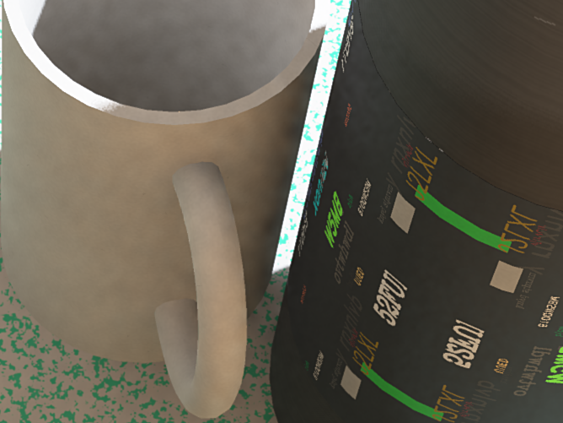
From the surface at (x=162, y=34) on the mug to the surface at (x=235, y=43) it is 1.9 cm.
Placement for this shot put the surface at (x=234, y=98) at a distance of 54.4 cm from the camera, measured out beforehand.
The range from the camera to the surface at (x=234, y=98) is 54.4 cm.
